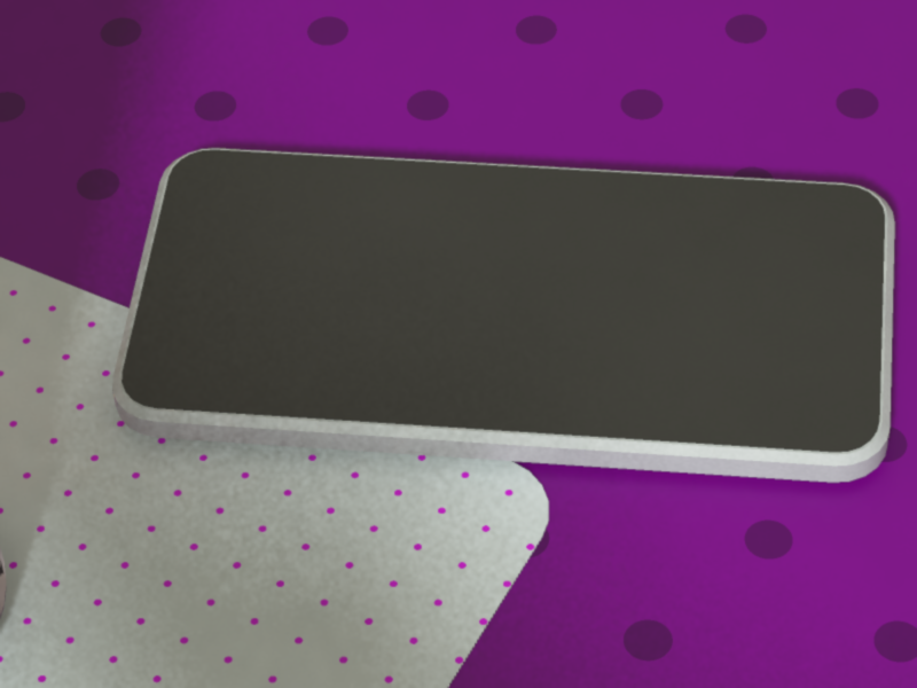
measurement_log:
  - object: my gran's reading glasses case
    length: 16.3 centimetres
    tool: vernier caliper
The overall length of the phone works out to 14.7 centimetres.
